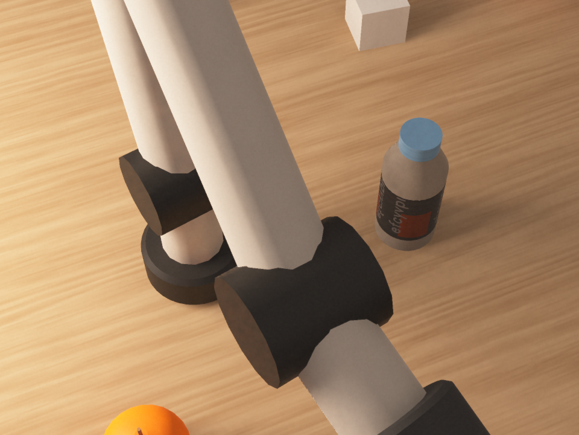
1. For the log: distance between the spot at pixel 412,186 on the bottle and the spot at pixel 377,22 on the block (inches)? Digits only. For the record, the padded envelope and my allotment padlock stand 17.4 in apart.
8.9
